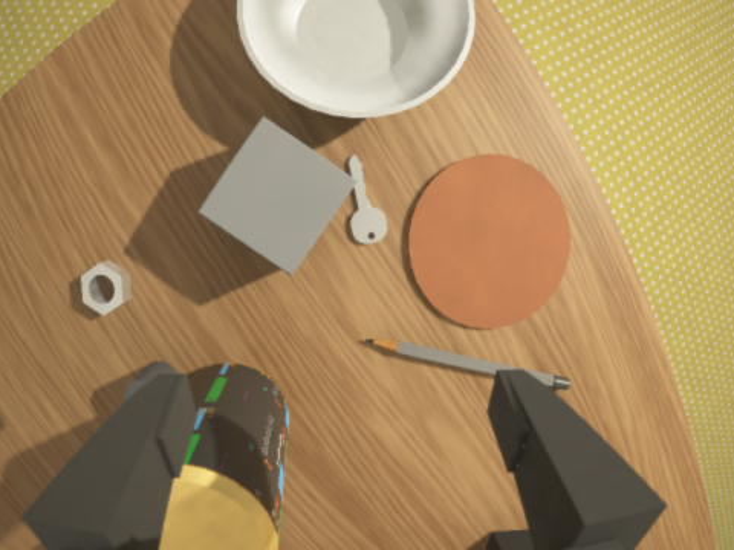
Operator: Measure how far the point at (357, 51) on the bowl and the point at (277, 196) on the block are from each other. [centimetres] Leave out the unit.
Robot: 10.2
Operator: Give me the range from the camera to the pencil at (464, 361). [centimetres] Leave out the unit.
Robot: 27
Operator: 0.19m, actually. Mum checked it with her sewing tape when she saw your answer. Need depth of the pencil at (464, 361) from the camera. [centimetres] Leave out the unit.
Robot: 19
